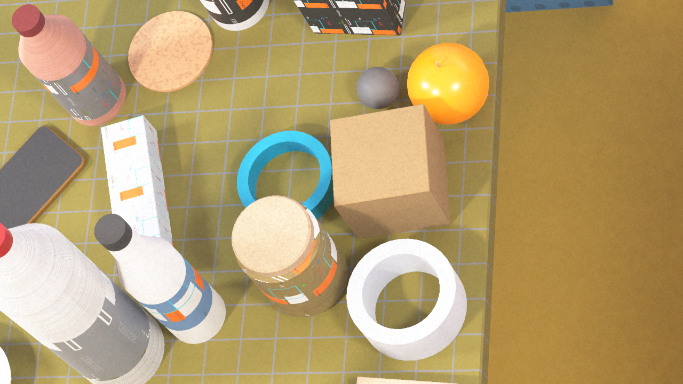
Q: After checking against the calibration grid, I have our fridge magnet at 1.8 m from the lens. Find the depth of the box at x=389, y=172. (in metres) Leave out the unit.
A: 1.91
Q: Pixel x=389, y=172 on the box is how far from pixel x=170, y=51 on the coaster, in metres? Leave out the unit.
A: 0.34
